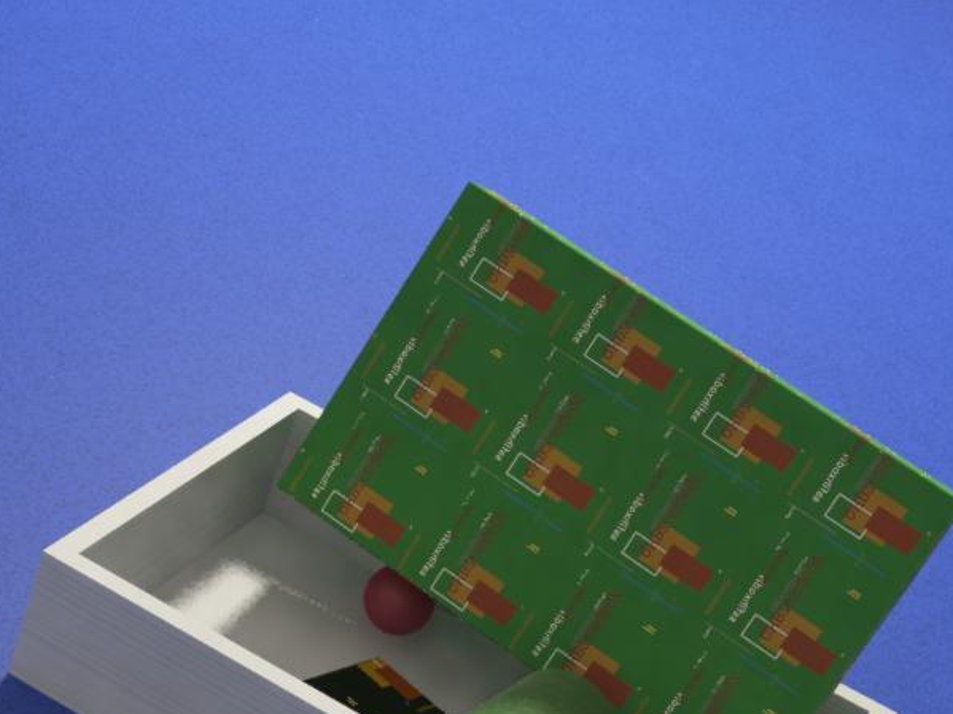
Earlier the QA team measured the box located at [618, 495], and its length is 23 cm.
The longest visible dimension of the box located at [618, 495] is 23 cm.
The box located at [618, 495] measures 15 cm across.
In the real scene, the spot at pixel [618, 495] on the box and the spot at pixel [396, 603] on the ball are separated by 11 cm, point to point.
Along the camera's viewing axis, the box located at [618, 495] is 92 cm out.
